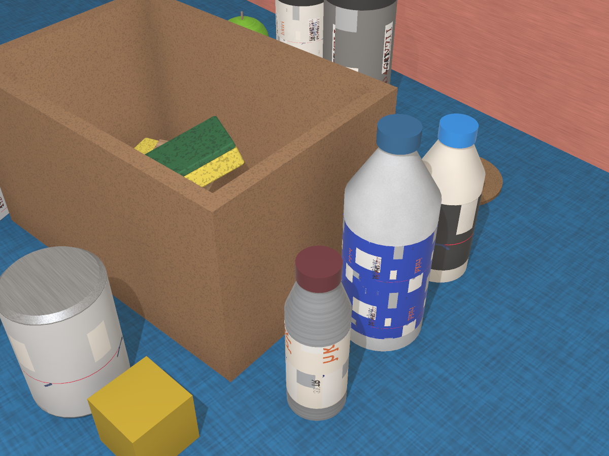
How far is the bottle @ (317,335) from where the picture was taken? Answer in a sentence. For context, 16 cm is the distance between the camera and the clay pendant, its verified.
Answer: The distance between the lens and the bottle @ (317,335) is 46.3 cm.
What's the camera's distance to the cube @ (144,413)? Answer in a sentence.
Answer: The depth of the cube @ (144,413) is 47.2 cm.
